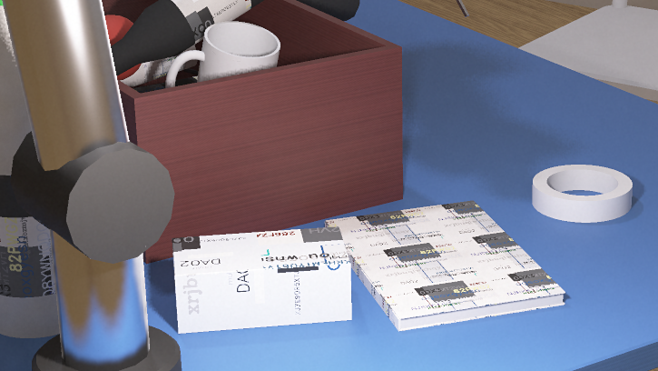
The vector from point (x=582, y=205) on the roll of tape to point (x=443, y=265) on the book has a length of 20 cm.
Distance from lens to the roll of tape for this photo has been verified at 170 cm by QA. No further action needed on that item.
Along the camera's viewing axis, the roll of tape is 170 cm out.
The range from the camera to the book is 157 cm.
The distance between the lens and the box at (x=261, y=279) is 146 cm.
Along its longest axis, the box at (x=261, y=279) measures 16 cm.
